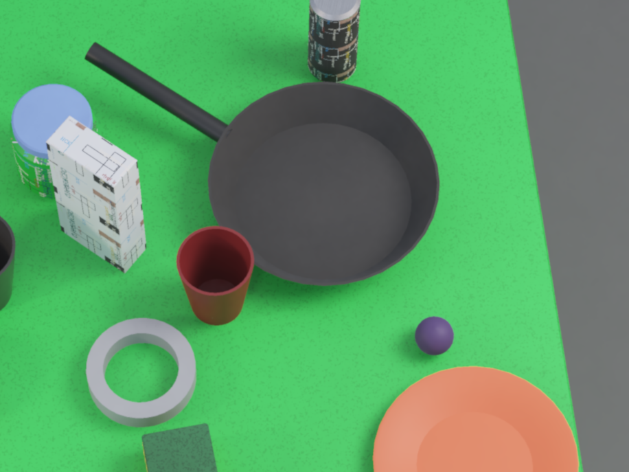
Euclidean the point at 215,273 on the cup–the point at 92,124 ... 0.2 m.
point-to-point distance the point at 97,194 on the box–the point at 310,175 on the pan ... 0.27 m.
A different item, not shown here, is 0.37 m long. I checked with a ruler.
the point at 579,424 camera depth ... 3.1 m.
